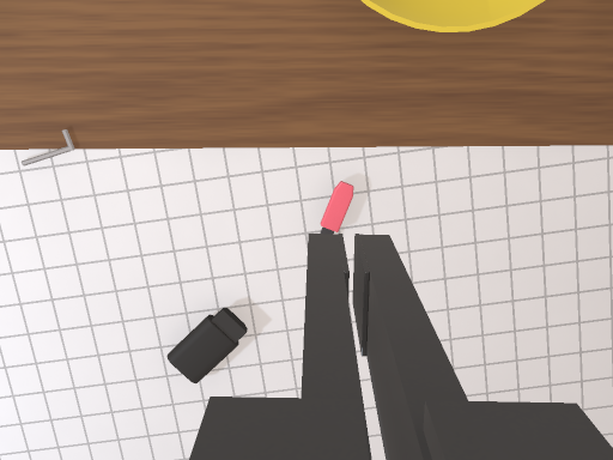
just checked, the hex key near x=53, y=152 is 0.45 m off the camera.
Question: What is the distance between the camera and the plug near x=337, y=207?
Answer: Roughly 0.455 m

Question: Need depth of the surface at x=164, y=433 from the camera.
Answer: Roughly 0.51 m

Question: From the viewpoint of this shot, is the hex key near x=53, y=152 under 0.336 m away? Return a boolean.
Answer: False

